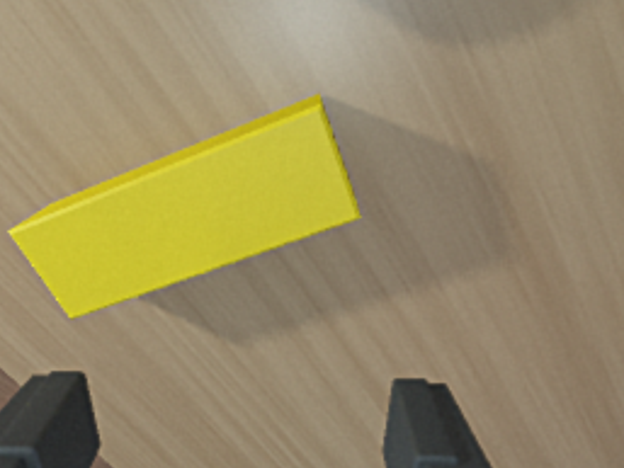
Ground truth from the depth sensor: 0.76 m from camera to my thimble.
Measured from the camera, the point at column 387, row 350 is 0.2 m away.
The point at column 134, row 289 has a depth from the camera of 0.15 m.
